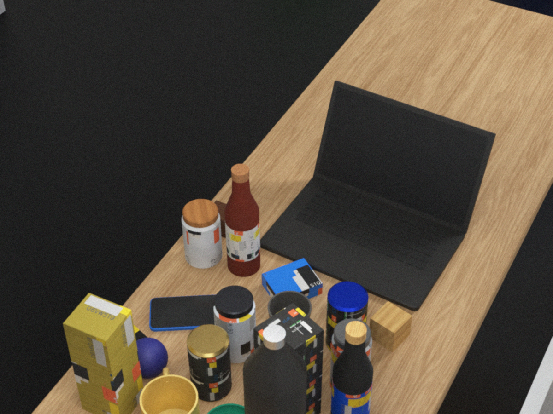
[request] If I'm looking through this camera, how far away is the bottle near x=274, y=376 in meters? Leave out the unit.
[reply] 1.37
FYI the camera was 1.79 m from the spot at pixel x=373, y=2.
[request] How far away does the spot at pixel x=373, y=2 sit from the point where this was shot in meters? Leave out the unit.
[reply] 1.79
